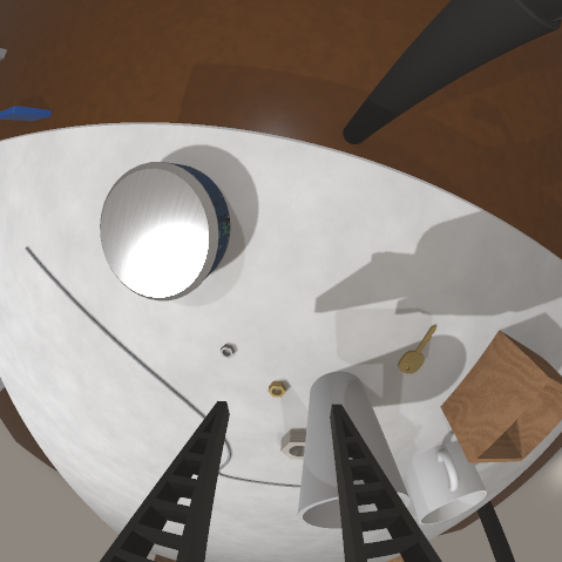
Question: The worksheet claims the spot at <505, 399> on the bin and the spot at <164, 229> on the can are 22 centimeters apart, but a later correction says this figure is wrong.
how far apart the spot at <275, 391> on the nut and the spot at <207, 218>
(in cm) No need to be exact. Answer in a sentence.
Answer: Taking depth into account, the spot at <275, 391> on the nut and the spot at <207, 218> are 15 centimeters apart.

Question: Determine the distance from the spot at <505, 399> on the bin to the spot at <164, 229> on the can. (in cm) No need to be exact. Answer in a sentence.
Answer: As the crow flies, the spot at <505, 399> on the bin to the spot at <164, 229> on the can is 27 centimeters.

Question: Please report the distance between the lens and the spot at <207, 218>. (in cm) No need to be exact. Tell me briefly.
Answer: The spot at <207, 218> is at a depth of 13 centimeters.

